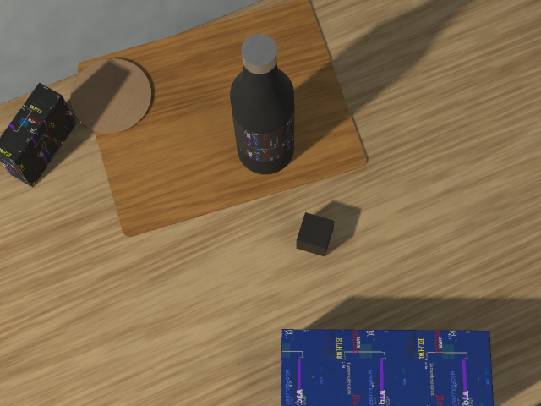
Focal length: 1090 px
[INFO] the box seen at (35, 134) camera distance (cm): 107.4
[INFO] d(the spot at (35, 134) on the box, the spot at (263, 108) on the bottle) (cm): 24.4
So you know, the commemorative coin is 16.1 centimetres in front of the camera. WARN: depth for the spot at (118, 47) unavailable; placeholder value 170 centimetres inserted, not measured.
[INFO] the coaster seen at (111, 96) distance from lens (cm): 115.8
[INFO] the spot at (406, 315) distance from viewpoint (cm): 108.4
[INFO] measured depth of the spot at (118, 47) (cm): 186.7
